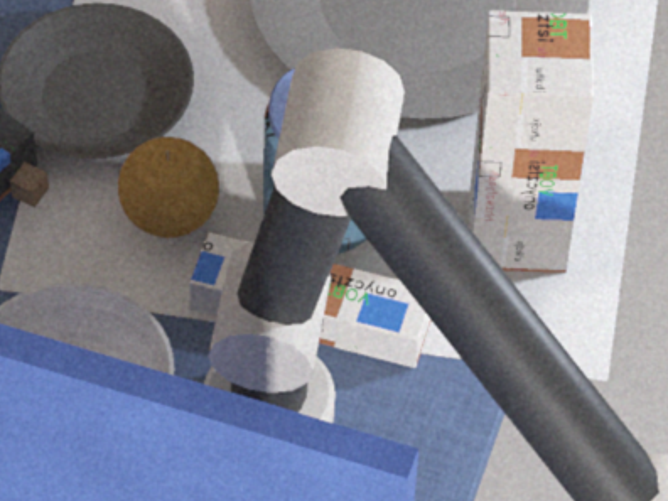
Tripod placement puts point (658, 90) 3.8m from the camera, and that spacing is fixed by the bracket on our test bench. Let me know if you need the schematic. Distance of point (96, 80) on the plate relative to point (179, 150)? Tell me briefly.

I get 0.17m.

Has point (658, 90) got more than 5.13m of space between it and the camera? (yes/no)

No.

